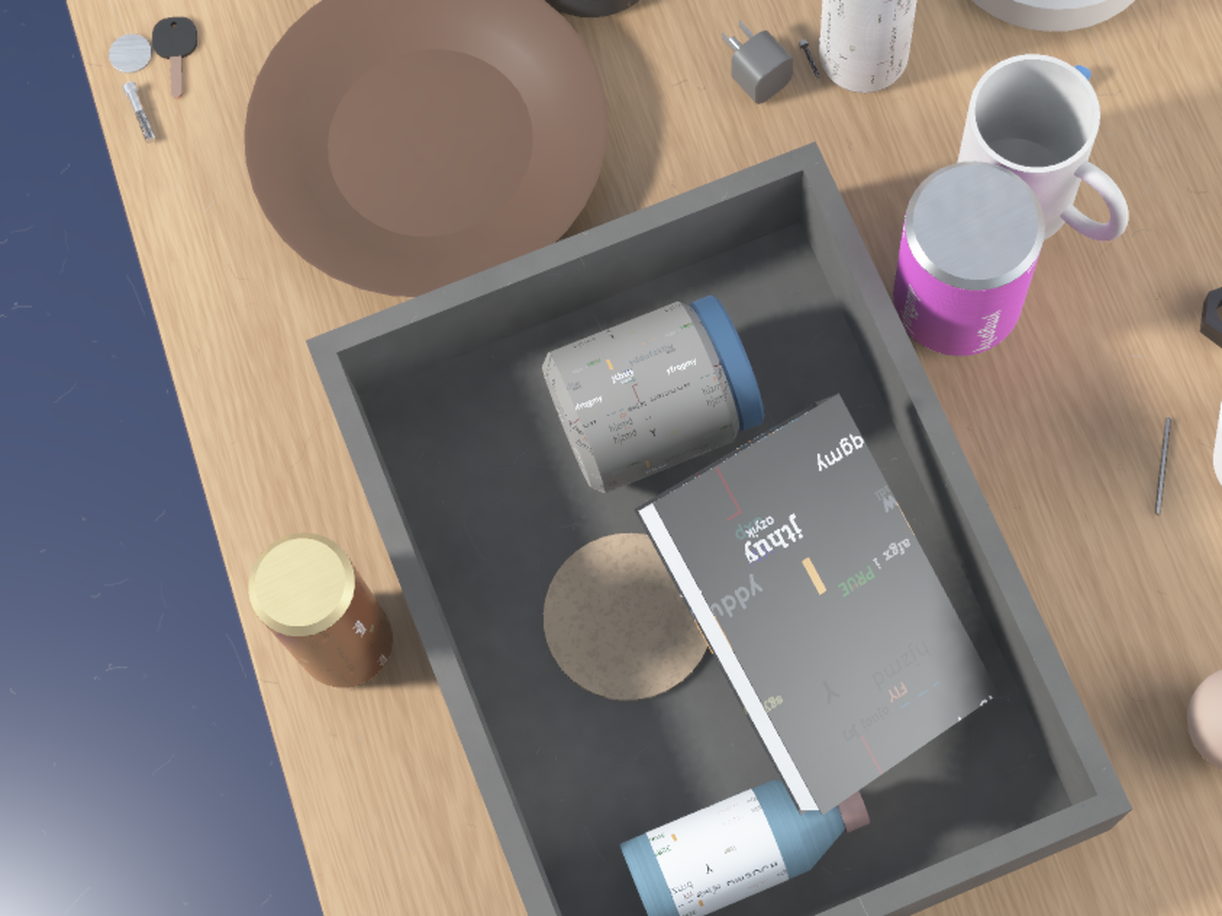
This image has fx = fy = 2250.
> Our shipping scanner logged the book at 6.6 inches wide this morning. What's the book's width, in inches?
6.6 inches
